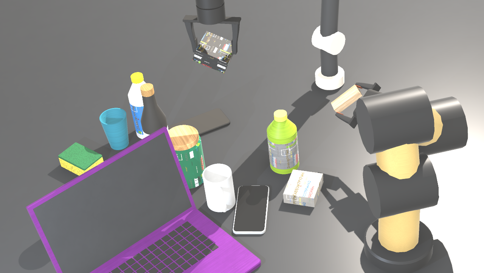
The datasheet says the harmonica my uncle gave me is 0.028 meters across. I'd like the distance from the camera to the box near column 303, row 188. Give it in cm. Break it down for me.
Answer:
Actual size ≈ 7.8 cm
Edge pixels: (286, 185), (320, 190)
Size in pixels = √((320 - 286)² + (190 - 185)²) = 34 px
Focal length ≈ 840 px
Depth = focal length × actual size / size in pixels = 840 × 7.8 / 34 = 192.7 cm
